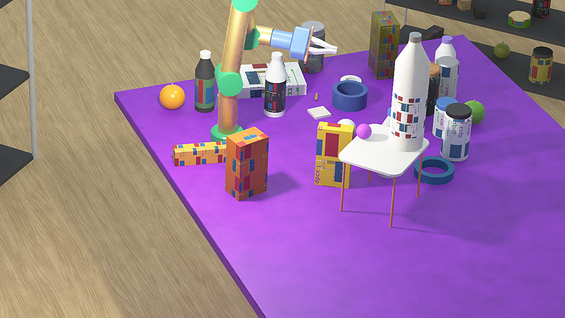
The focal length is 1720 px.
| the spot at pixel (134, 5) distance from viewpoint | 6.95 meters |
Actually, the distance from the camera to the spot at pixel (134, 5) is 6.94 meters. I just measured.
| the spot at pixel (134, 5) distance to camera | 6.94 meters |
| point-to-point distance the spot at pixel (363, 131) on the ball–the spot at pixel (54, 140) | 1.93 meters |
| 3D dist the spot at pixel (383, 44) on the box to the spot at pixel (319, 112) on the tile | 0.31 meters |
